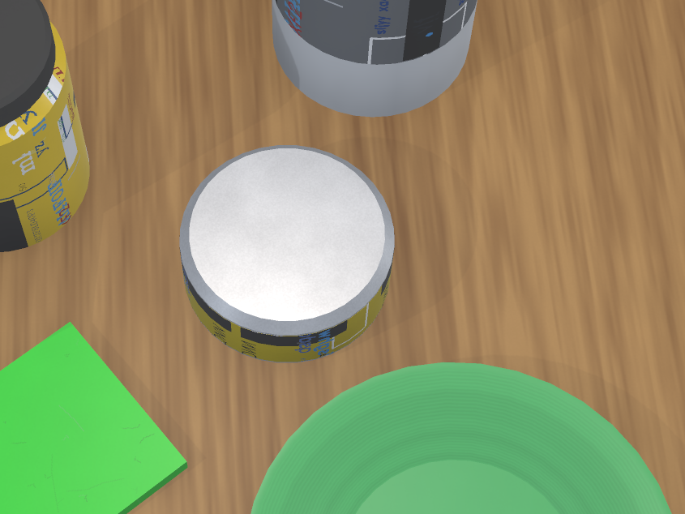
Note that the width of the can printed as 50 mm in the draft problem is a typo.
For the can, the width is 83 mm.
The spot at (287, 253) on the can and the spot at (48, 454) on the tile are 121 mm apart.
